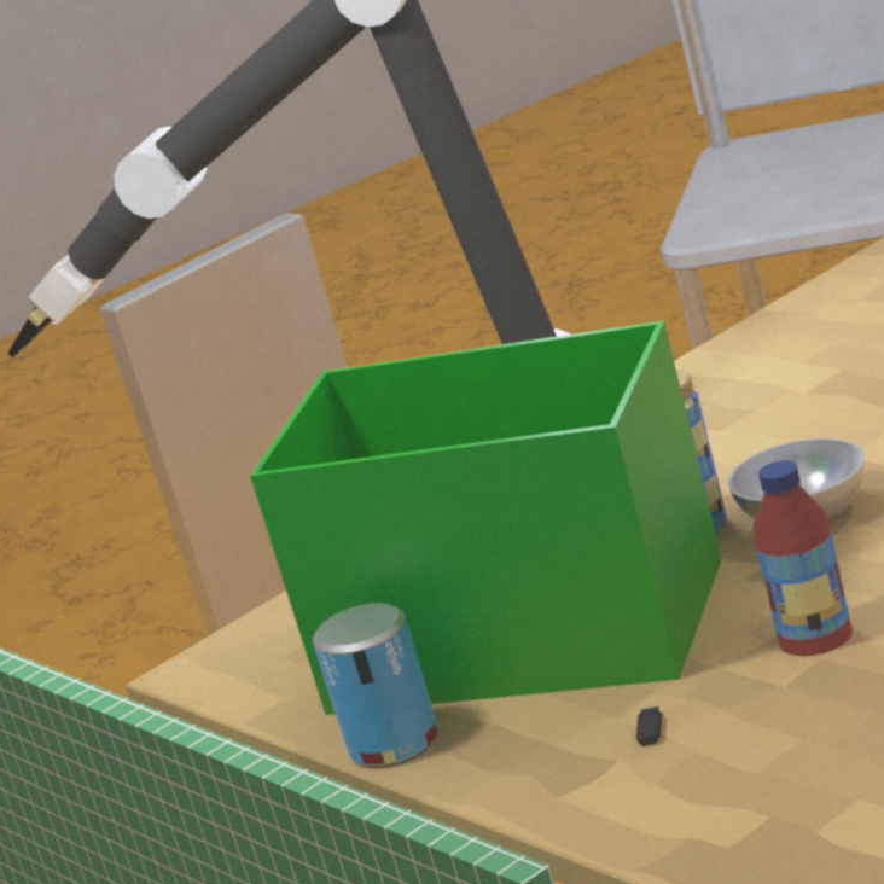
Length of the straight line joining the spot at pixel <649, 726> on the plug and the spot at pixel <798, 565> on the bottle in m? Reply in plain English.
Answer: Looks like 0.17 meters.
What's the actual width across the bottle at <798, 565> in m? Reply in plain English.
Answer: 0.06 meters
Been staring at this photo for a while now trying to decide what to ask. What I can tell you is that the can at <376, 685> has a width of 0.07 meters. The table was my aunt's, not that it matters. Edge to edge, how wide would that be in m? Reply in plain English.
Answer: Using the given value, 0.07 meters.
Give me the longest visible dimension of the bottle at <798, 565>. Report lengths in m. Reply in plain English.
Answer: 0.15 meters end to end.
